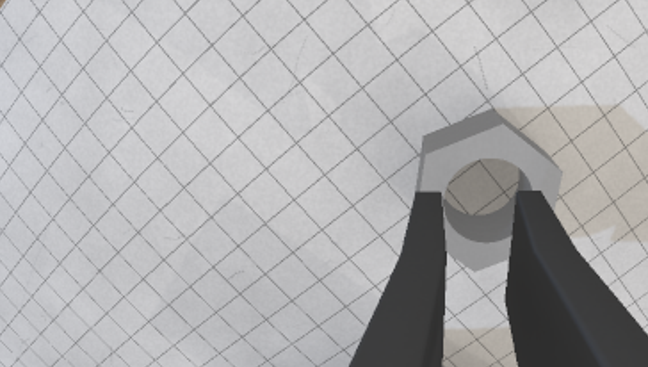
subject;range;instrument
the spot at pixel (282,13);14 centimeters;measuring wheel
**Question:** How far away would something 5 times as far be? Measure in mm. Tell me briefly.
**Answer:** That comes to 700 mm.

